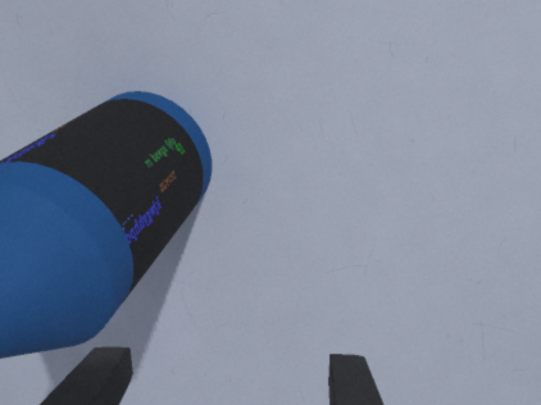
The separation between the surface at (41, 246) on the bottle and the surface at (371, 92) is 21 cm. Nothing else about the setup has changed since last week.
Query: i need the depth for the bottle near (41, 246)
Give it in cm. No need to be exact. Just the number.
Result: 22
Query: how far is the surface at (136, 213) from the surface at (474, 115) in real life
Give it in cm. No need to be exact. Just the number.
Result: 21
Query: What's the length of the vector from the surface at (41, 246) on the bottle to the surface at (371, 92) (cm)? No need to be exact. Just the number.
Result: 21
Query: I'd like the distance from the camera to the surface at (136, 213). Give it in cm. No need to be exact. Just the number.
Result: 27
